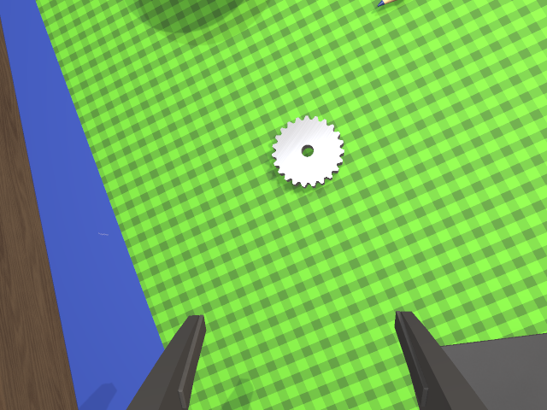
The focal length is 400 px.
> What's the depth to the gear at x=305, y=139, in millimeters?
244mm.
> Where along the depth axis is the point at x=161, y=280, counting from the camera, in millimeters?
259mm.
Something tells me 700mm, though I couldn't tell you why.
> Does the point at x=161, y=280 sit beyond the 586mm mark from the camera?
No.
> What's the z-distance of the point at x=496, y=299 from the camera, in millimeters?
224mm.
